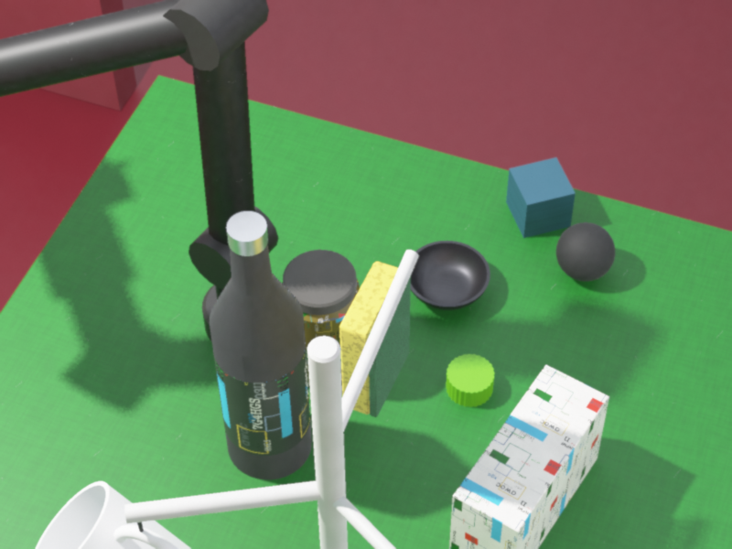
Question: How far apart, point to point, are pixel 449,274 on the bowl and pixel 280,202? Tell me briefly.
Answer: Around 19.5 centimeters.

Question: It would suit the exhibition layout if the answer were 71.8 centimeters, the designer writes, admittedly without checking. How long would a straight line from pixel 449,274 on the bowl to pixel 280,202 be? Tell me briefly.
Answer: About 19.5 centimeters, straight-line.

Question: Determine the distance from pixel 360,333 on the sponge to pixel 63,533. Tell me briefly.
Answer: Estimated: 30 centimeters.

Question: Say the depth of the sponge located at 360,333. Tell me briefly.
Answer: 114.9 centimeters.

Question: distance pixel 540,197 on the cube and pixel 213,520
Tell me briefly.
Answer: Close to 44.8 centimeters.

